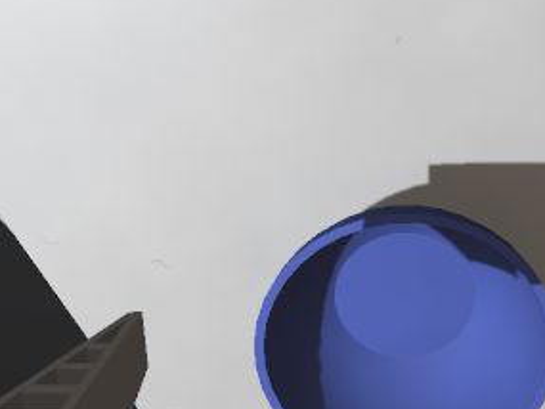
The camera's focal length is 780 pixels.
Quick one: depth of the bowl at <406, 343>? 0.283 meters
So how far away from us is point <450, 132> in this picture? 0.253 meters
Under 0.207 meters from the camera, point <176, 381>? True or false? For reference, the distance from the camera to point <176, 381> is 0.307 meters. false
